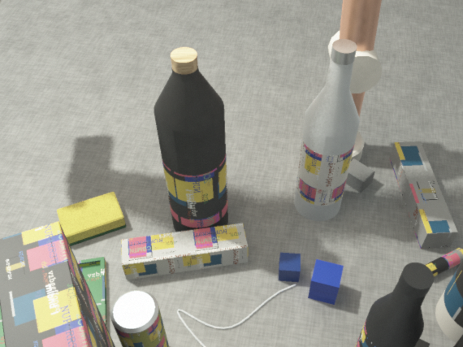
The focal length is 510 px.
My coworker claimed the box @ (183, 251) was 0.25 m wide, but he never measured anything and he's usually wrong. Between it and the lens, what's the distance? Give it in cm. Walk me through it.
Real size ~ 5.7 cm
Edges: (181, 232), (186, 270)
Apparent size = sqrt((186 - 181)**2 + (270 - 232)**2) = 38 px
Depth = focal length * real size / apparent size = 510 * 5.7 / 38 = 76.5 cm
